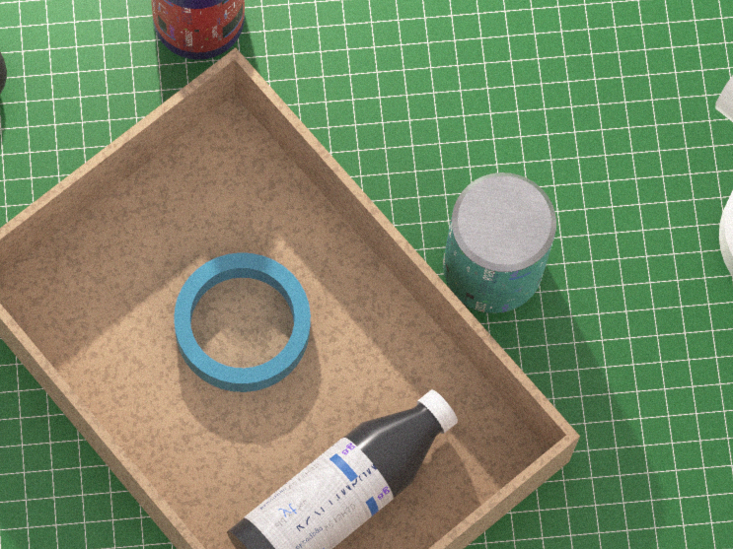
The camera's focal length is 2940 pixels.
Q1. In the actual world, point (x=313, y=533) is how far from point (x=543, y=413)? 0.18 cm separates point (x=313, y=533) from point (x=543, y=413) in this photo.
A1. I think there's been a mix-up: it looks like 0.18 m, not 0.18 cm.

